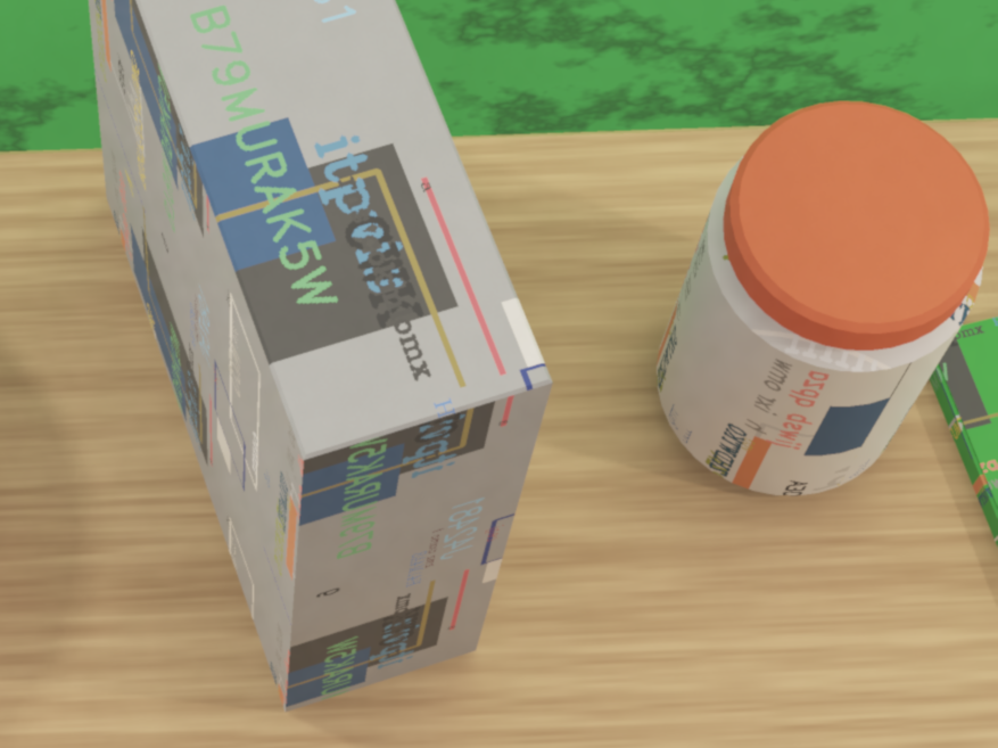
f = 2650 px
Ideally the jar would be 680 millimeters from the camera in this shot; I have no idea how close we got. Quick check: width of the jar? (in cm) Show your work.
Depth ≈ 70.3 cm
Edge pixels: (694, 252), (947, 345)
Size in pixels = √((947 - 694)² + (345 - 252)²) = 270 px
Real size = depth · size in pixels / focal length = 70.3 · 270 / 2650 = 7.2 cm
